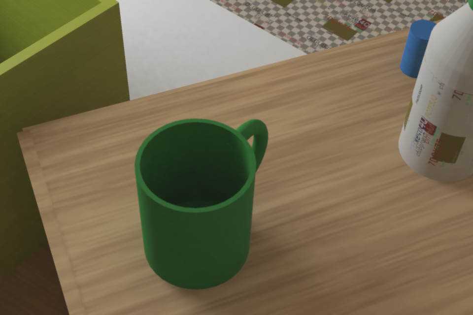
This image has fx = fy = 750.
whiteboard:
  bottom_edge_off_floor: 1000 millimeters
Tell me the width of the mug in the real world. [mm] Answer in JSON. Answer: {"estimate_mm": 67}
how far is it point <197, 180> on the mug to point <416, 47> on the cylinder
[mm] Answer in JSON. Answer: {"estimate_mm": 212}
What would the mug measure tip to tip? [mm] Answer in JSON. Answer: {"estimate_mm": 109}
